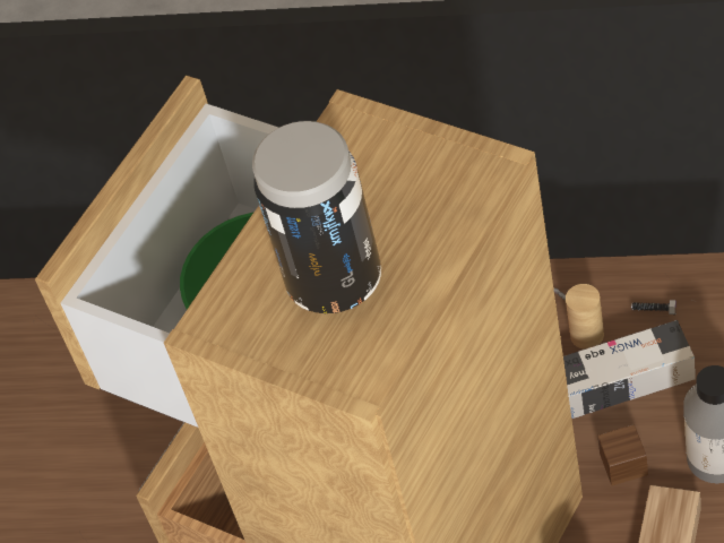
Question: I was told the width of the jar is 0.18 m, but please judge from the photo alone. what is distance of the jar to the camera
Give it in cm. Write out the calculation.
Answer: Real size ≈ 6.2 cm
Opposite edges: (269, 232), (365, 202)
Size in the image = √((365 − 269)² + (232 − 202)²) = 101 px
Focal length ≈ 2060 px
Depth = focal length × real size ÷ size in the image = 2060 × 6.2 ÷ 101 = 126.5 cm
